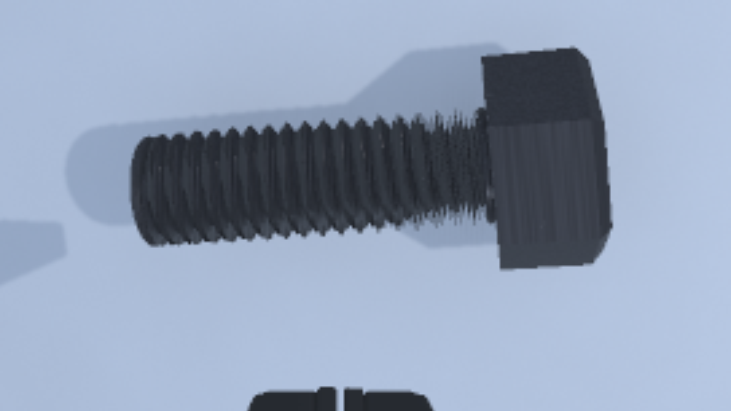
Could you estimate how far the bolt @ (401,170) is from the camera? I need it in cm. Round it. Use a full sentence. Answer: The distance from the camera to the bolt @ (401,170) is 16 centimetres.
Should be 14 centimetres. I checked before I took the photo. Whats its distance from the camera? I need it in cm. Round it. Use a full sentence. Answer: The bolt @ (401,170) has a depth from the camera of 14 centimetres.
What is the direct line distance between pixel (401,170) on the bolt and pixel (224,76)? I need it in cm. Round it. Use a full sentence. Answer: As the crow flies, pixel (401,170) on the bolt to pixel (224,76) is 4 centimetres.
